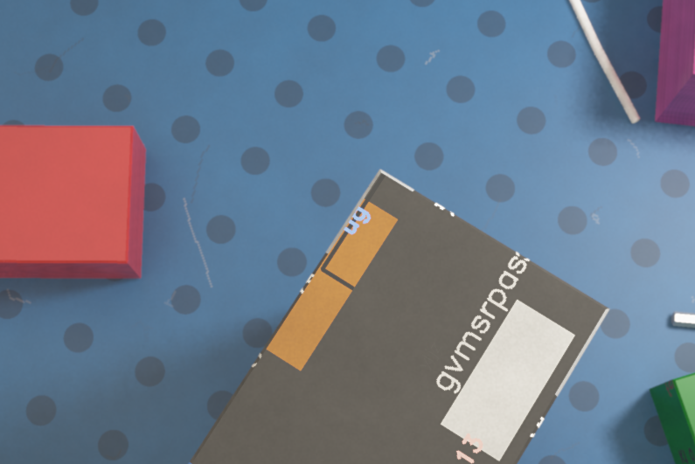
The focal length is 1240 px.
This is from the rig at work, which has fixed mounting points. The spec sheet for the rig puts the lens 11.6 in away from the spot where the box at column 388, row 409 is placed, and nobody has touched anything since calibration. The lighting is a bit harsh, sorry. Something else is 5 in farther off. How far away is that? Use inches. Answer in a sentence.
That comes to 16.6 in.
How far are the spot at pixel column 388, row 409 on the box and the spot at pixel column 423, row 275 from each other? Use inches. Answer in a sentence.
I get 1.3 in.
